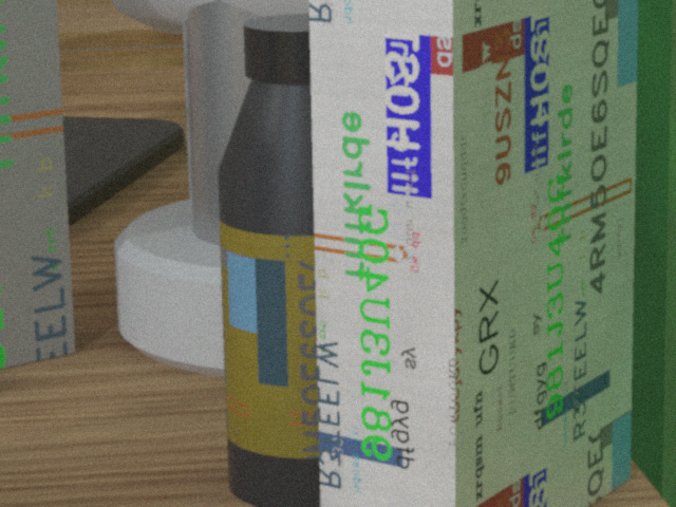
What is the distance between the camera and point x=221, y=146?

approx. 26.5 inches

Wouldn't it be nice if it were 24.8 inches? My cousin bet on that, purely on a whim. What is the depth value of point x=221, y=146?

approx. 26.5 inches

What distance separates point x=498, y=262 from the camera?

approx. 19.5 inches

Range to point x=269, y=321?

approx. 21.4 inches

